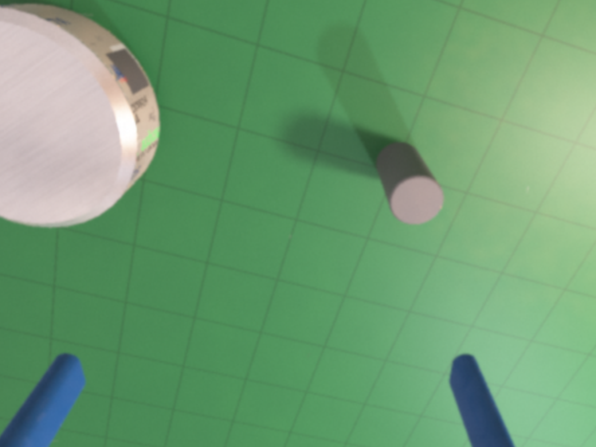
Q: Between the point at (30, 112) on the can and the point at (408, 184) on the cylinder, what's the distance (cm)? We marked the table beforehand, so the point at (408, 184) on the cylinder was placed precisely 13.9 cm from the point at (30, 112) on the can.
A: 13.9 cm
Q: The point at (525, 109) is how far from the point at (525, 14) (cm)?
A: About 4 cm
